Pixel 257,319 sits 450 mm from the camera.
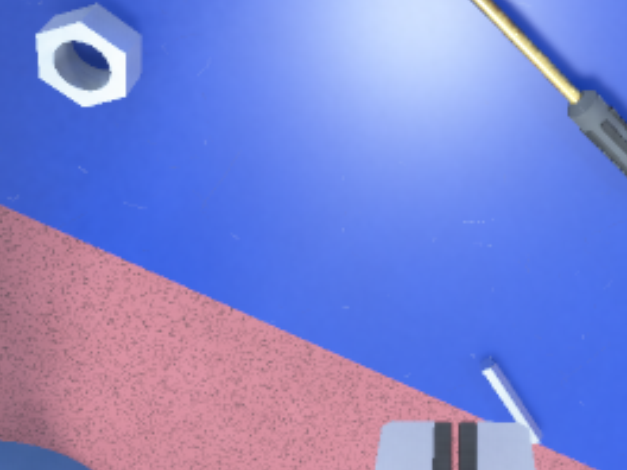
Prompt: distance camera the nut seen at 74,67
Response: 349 mm.

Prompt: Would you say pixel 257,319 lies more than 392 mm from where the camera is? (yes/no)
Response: Yes.

